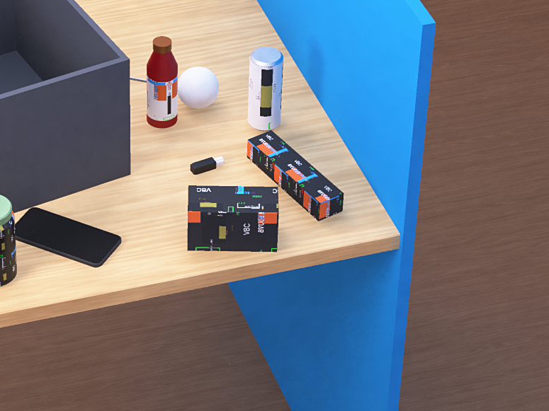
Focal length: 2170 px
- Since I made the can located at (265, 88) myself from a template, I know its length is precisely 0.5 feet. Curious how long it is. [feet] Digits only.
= 0.5
